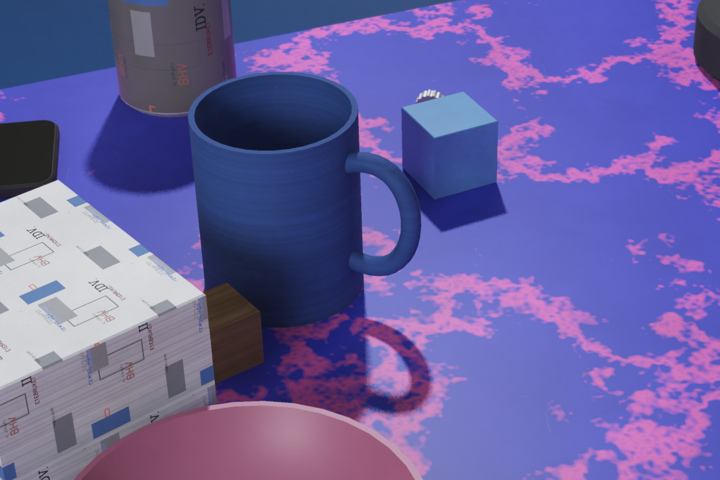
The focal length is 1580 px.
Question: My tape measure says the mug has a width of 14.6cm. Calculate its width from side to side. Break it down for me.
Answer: Real size = 14.6 cm (from the question)
There's nothing to calculate: the width is 14.6 cm.
